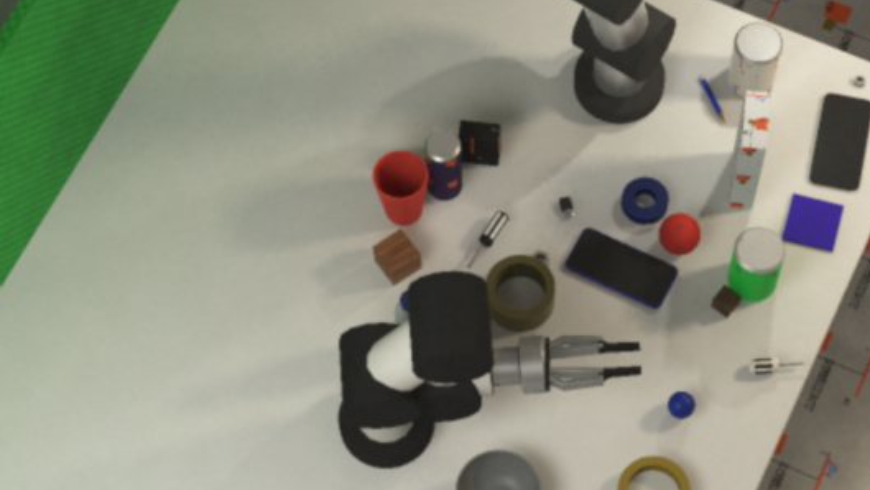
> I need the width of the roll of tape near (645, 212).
~0.2 ft.
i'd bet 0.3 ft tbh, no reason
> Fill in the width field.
~0.2 ft.
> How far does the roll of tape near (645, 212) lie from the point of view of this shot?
~10 ft.
